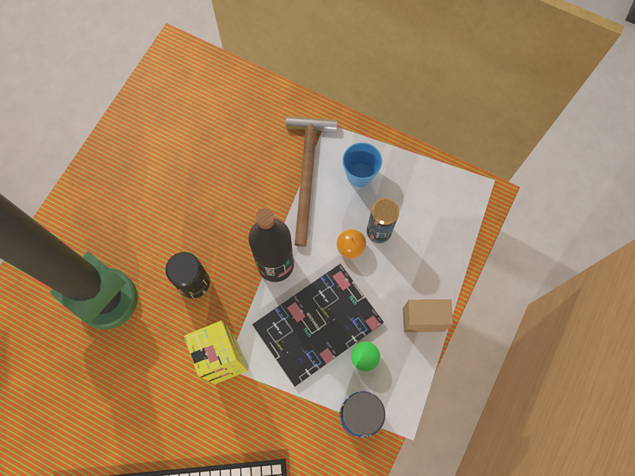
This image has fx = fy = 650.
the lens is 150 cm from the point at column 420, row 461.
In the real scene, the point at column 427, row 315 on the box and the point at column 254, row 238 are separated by 28.1 cm, point to point.
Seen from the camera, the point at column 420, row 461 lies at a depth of 150 cm.
